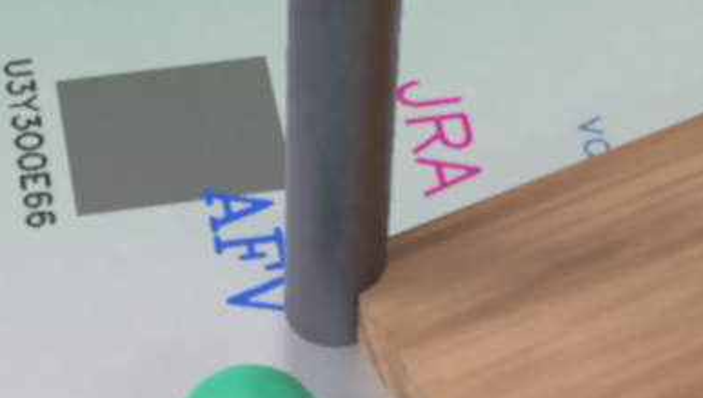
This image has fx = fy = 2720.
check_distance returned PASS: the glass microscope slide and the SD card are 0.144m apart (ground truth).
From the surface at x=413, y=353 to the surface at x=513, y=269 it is 0.029m.
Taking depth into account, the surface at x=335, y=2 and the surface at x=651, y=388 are 0.105m apart.
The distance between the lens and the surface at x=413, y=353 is 0.518m.
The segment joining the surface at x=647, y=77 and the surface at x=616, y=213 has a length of 0.055m.
